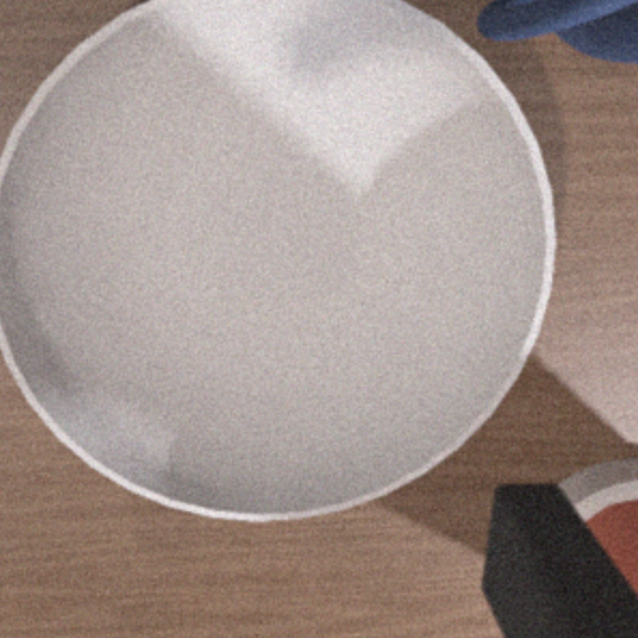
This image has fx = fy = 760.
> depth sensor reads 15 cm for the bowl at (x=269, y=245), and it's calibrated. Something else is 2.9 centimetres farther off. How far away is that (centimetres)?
17.9
